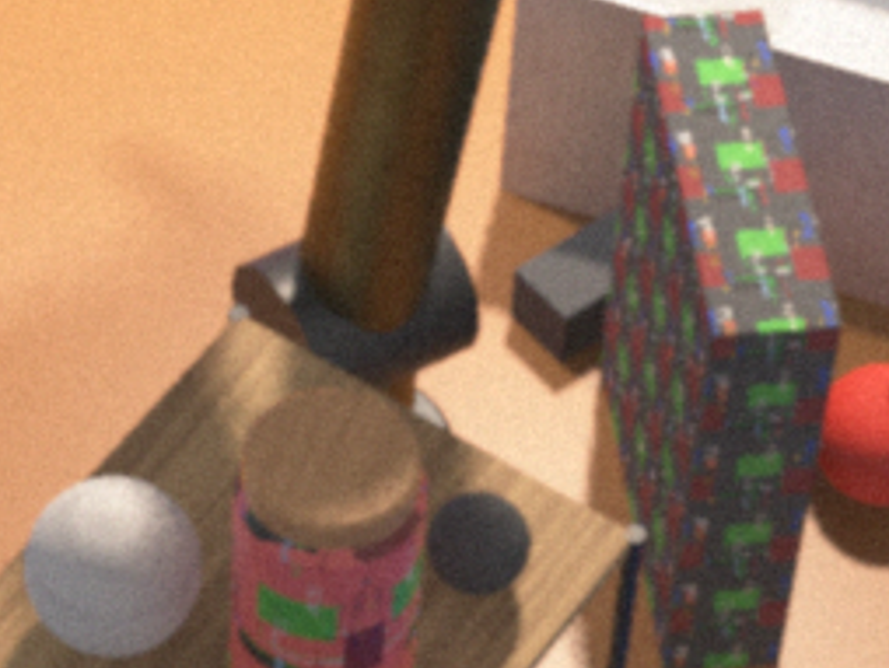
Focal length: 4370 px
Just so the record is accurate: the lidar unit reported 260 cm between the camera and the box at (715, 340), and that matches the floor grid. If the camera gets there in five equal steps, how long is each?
That comes to 52 cm.

